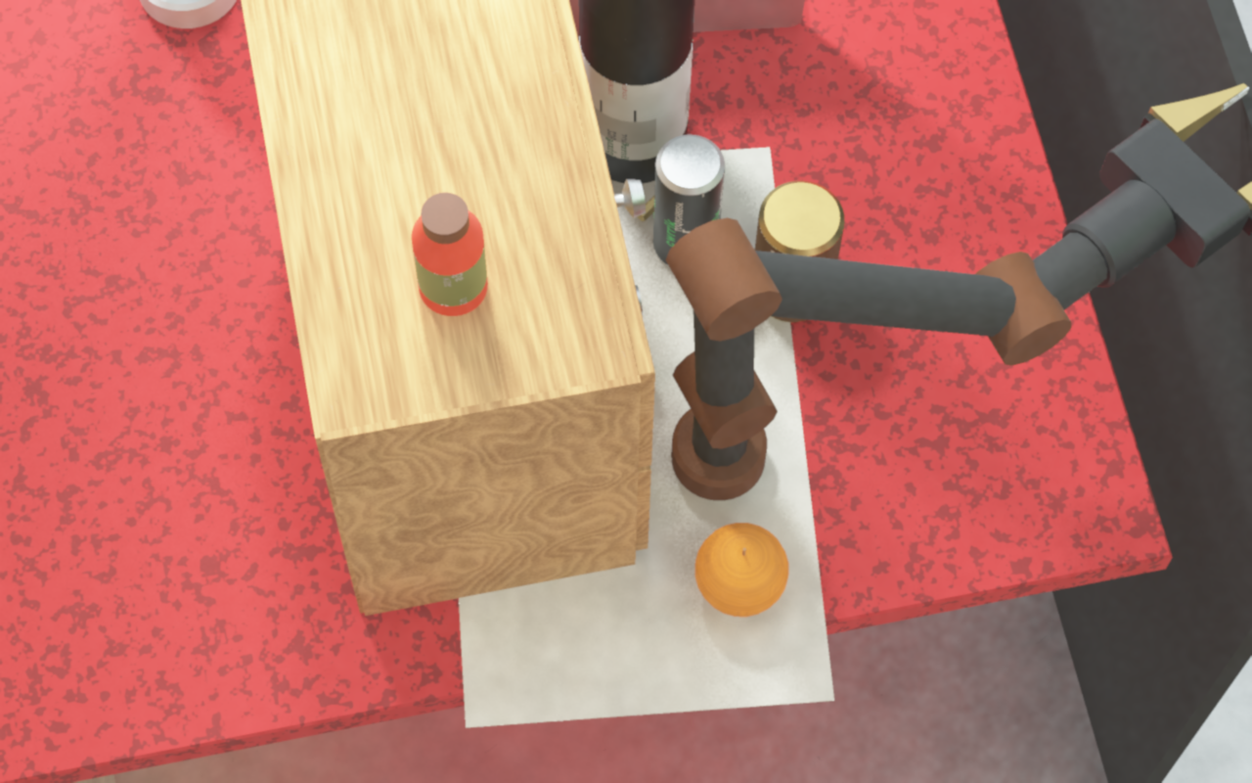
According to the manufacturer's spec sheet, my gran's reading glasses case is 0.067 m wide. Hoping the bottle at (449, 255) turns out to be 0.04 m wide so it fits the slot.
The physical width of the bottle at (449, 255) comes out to 0.05 m.
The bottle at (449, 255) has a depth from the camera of 1.63 m.
